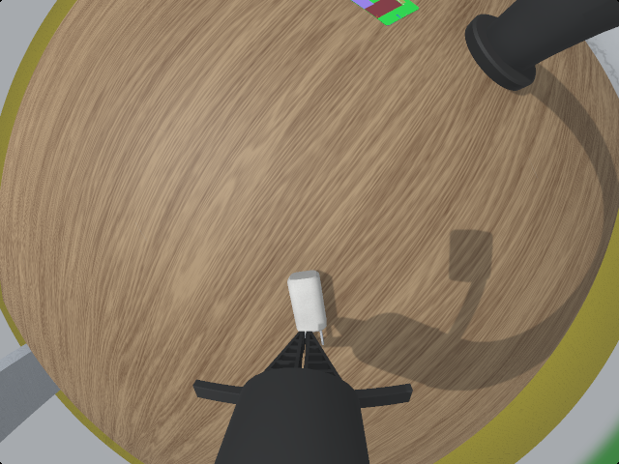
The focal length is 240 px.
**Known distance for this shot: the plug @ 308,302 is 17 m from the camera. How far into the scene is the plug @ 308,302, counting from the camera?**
17 m can't be right. It looks like about 17.2 centimeters.

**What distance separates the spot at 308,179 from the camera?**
Approximately 18.1 centimeters

